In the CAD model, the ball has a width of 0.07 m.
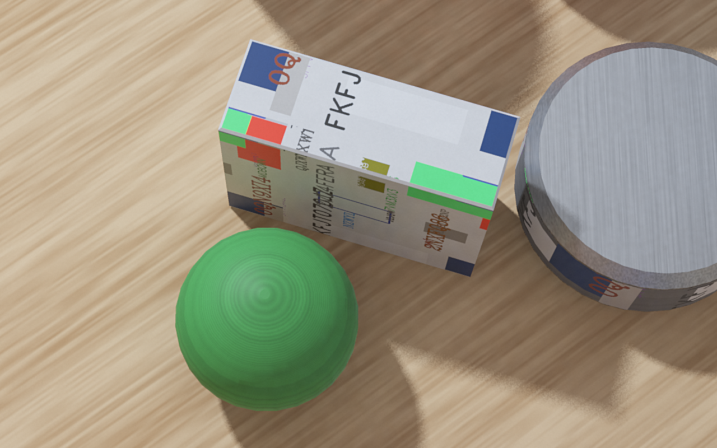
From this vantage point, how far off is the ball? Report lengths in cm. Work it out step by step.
Physical span ≈ 7.0 cm (from the question)
Endpoints: (175, 319), (358, 319)
Span in pixels = 358 - 175 = 183 px
Focal length ≈ 1570 px
Depth = focal length × physical span / span in pixels = 1570 × 7.0 / 183 = 60.1 cm
